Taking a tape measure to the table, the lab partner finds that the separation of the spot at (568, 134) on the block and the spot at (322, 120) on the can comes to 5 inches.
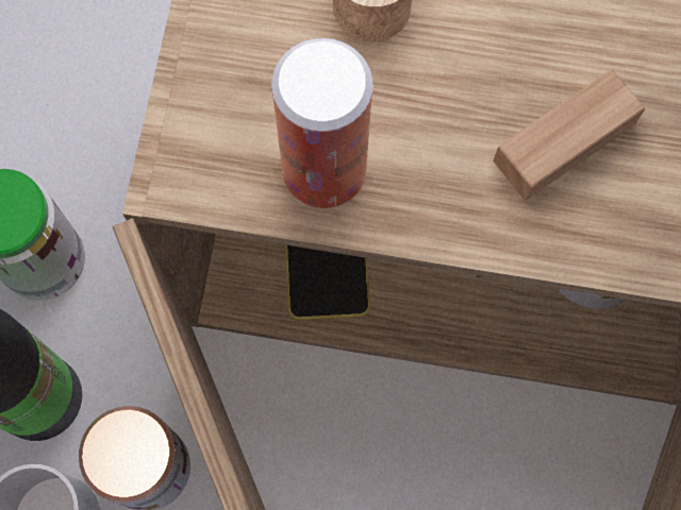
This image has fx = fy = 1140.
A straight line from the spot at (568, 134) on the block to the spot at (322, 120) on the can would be 5 inches long.
